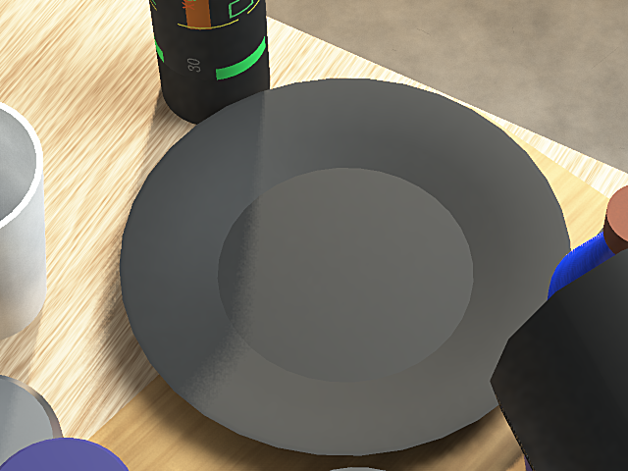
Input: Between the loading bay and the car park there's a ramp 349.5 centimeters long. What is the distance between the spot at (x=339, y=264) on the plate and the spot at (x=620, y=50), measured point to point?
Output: In the real scene, the spot at (x=339, y=264) on the plate and the spot at (x=620, y=50) are separated by 125.4 centimeters, point to point.
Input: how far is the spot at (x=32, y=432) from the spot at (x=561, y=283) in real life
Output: Between the spot at (x=561, y=283) and the spot at (x=32, y=432), the distance is 26.2 centimeters.
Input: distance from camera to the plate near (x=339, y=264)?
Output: The distance from the camera to the plate near (x=339, y=264) is 95.8 centimeters.
